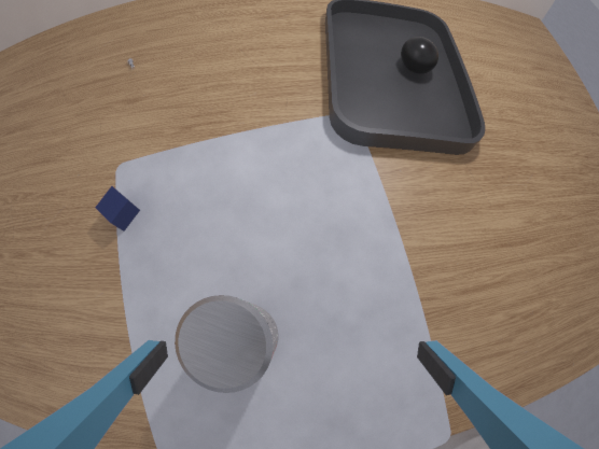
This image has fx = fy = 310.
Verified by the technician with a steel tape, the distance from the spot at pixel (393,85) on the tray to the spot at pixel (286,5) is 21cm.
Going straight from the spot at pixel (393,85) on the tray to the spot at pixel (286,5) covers 21cm.
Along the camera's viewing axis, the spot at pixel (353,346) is 25.3cm out.
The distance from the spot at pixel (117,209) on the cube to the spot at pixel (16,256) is 17.3cm.
